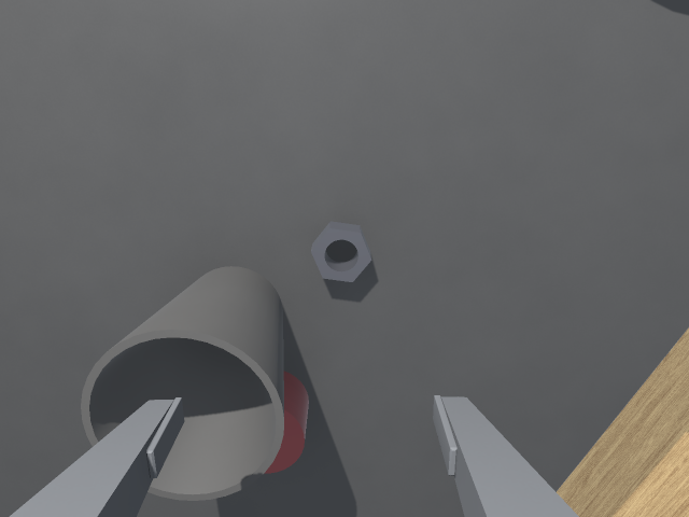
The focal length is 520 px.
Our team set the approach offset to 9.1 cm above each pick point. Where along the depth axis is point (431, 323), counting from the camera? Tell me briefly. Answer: Close to 27.5 cm.
